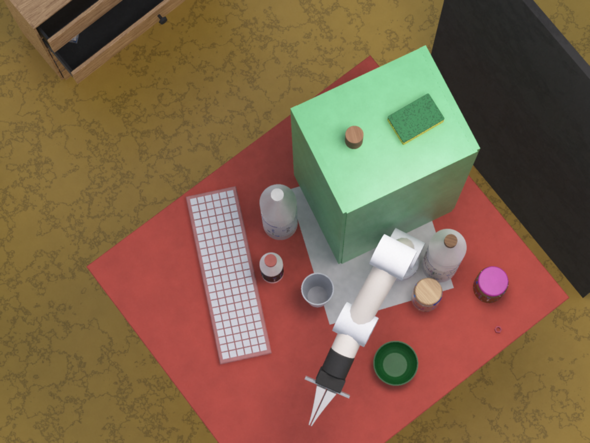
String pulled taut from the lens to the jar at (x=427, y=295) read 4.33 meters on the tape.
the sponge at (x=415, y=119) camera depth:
3.8 meters
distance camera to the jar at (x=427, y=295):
4.33 meters
